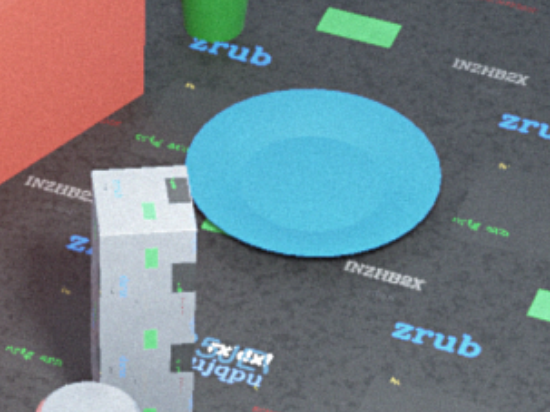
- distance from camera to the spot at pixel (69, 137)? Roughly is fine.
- 11 ft
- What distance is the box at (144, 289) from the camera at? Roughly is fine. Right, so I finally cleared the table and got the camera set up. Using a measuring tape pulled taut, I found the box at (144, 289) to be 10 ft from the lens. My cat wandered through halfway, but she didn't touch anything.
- 10 ft
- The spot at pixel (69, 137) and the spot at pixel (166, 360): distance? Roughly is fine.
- 1 ft
